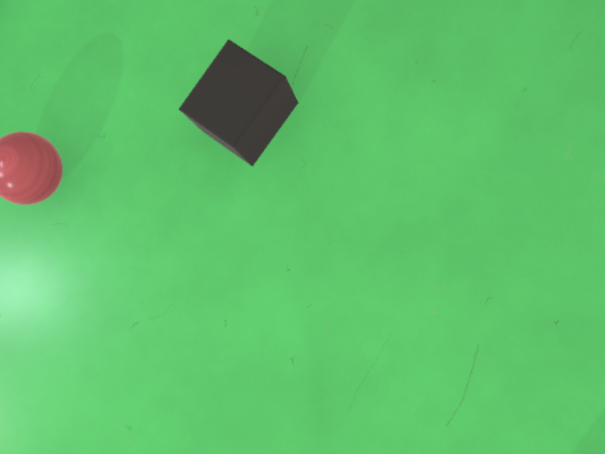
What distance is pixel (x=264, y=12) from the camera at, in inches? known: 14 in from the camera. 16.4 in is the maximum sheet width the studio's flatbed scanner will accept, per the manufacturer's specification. 14 in
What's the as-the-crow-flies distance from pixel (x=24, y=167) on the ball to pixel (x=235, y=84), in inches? 4.9 in
